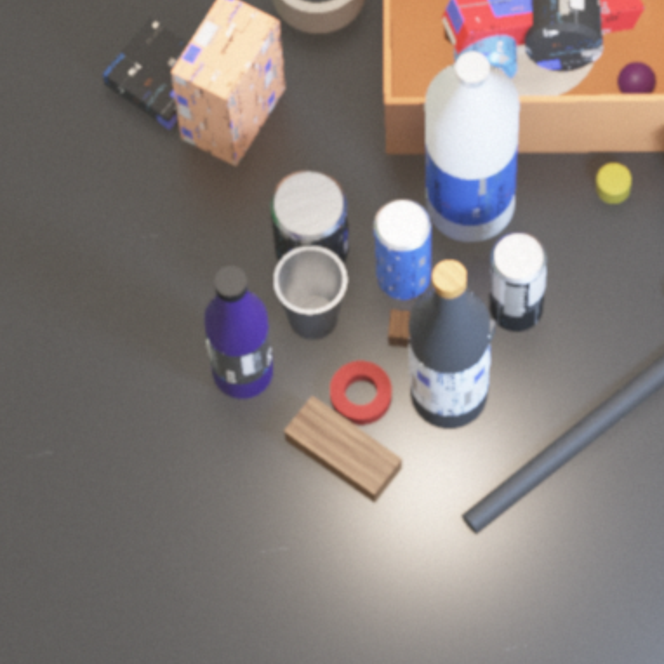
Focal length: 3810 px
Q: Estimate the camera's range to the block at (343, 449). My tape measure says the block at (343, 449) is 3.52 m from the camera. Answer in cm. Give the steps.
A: Distance from the camera ≈ 352.0 cm, as given
Answer: 352.0 cm
